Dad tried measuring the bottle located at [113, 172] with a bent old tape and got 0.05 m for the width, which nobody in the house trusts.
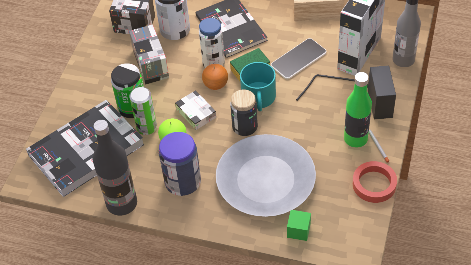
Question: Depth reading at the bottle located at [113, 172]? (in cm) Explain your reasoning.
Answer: Actual span ≈ 7.4 cm
Endpoints: (96, 171), (128, 163)
Apparent span = √((128 − 96)² + (171 − 163)²) = 33 px
Focal length ≈ 890 px
Depth = focal length × actual span / apparent span = 890 × 7.4 / 33 = 199.6 cm
